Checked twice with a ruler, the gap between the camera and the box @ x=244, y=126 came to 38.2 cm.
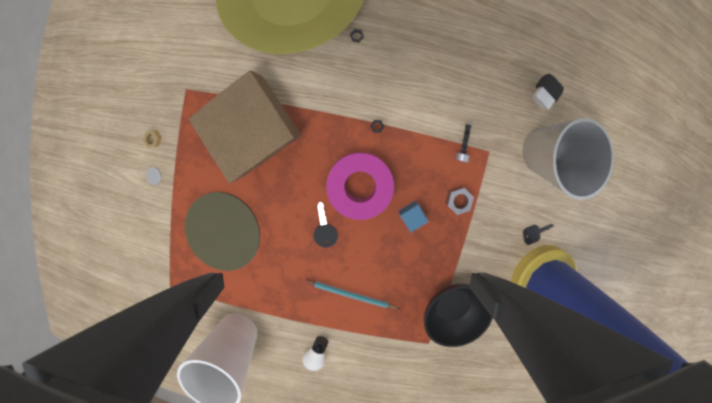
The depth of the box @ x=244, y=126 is 38.2 cm.
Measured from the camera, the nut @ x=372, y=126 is 42.8 cm away.
